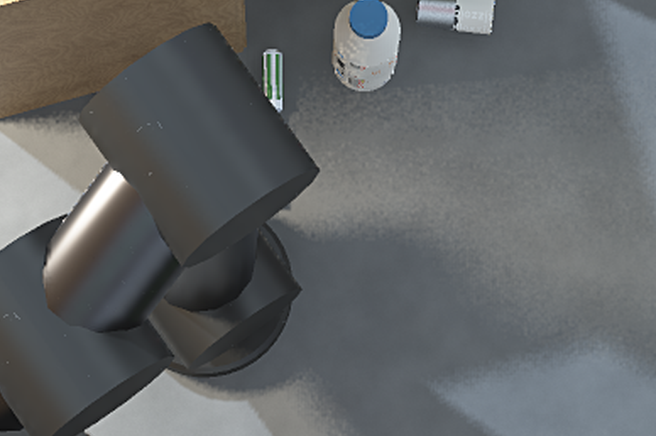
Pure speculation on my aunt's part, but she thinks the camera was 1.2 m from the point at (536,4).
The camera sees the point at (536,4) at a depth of 3 m.
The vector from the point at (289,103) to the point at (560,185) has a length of 0.2 m.
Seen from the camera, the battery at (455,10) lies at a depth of 2.9 m.
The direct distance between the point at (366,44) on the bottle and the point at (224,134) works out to 0.6 m.
